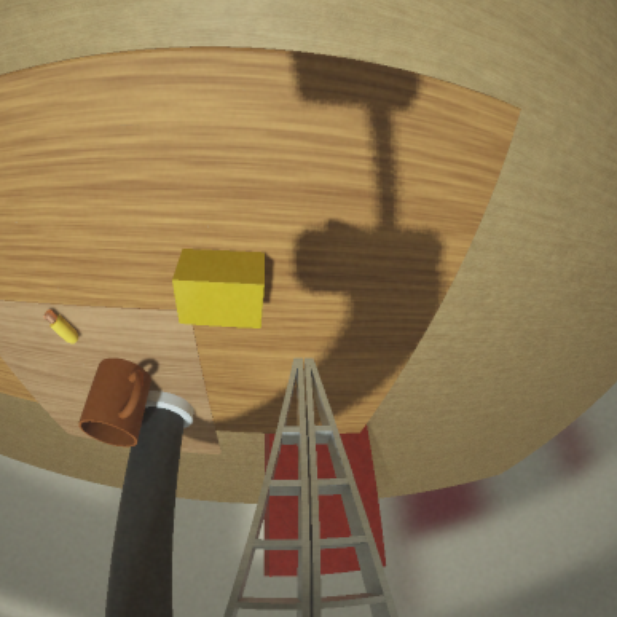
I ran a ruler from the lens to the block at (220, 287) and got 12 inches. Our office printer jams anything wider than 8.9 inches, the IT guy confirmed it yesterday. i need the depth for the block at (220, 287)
The camera is 12 inches from the block at (220, 287).
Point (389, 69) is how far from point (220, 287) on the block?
9.6 inches
